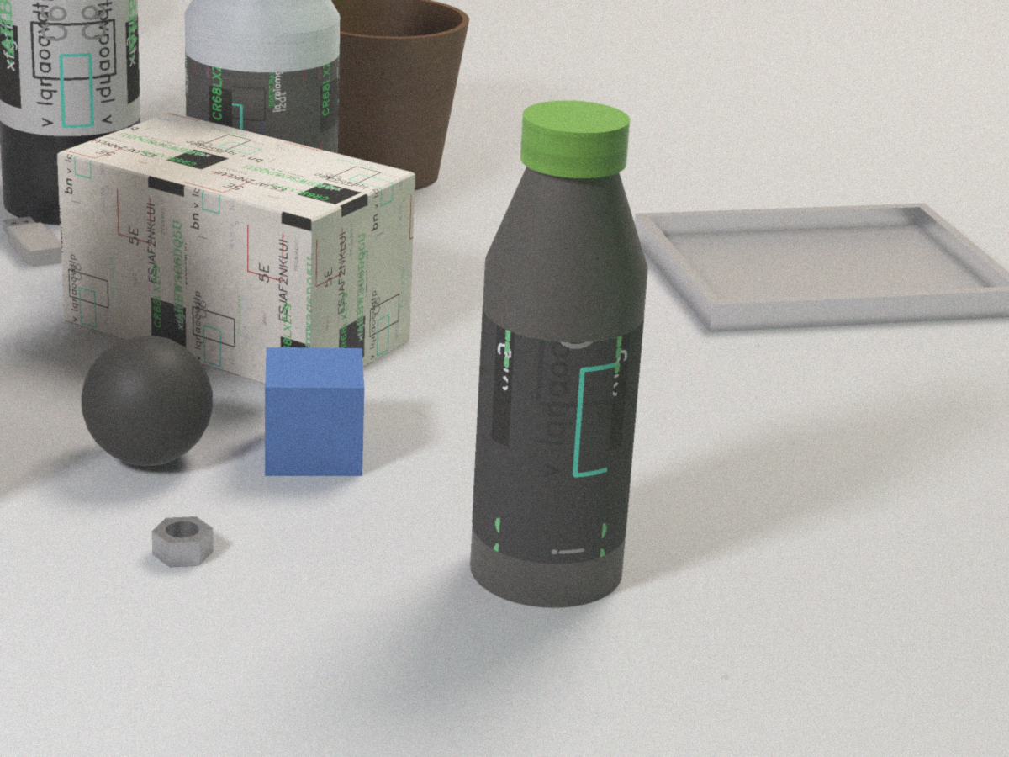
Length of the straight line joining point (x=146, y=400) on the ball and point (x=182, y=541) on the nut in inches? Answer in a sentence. Between point (x=146, y=400) on the ball and point (x=182, y=541) on the nut, the distance is 2.3 inches.
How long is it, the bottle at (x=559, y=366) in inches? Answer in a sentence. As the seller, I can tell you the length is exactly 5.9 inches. The overall length of the bottle at (x=559, y=366) works out to 5.9 inches.
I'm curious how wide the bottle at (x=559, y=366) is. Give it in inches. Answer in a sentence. For the bottle at (x=559, y=366), the width is 1.8 inches.
